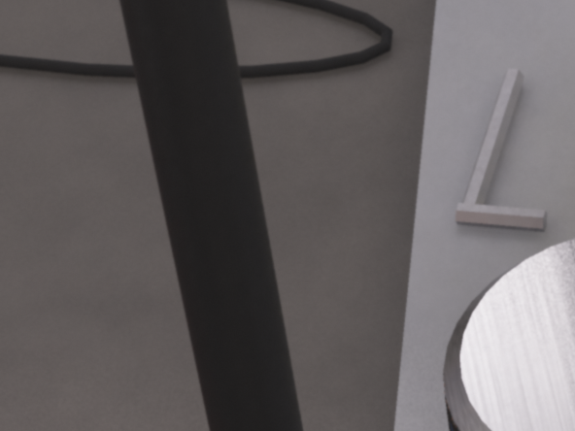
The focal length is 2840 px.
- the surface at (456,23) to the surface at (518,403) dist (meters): 0.179
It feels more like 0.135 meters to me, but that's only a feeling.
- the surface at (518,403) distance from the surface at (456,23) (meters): 0.179
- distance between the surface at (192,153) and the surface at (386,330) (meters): 0.274
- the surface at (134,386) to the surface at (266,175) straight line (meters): 0.079
